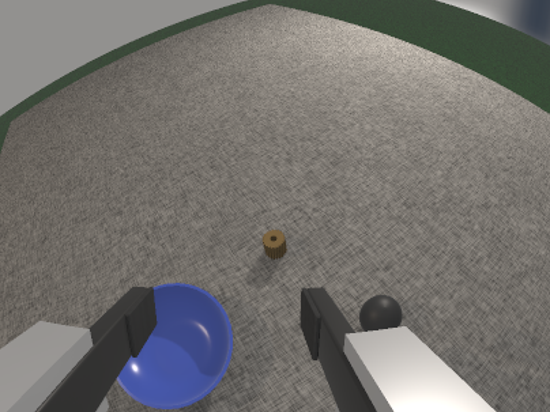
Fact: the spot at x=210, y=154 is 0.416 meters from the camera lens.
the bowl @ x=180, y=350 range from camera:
0.243 meters
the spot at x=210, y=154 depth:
0.416 meters
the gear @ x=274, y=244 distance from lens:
0.285 meters
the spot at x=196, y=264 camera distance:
0.304 meters
